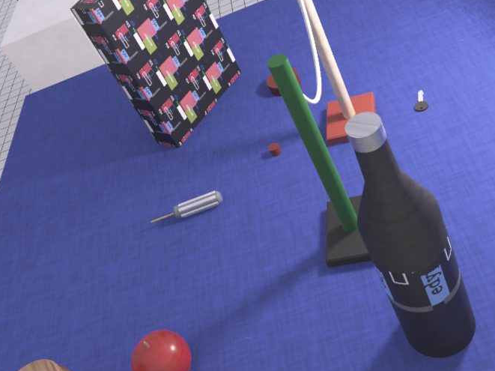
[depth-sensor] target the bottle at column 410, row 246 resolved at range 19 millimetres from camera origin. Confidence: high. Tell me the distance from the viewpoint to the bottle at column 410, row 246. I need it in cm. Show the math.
19 millimetres can't be right, so I'll go by the picture.
True span: about 7.3 cm
Opposite edges: (367, 251), (442, 218)
Apparent span = sqrt((442 - 367)^2 + (251 - 218)^2) = 82 px
Focal length: about 670 px
Depth = focal length * true span / apparent span = 670 * 7.3 / 82 = 59.6 cm
